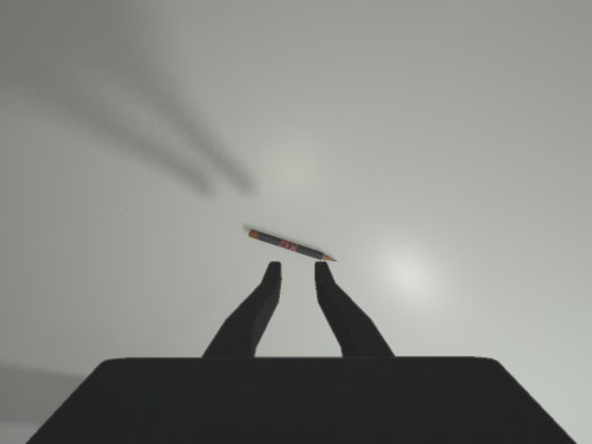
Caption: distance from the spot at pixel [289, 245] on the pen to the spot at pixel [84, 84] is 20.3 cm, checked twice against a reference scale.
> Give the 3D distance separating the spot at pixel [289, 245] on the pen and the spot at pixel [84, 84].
I get 20.3 cm.
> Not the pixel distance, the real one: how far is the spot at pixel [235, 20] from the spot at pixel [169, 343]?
Straight line: 30.6 cm.
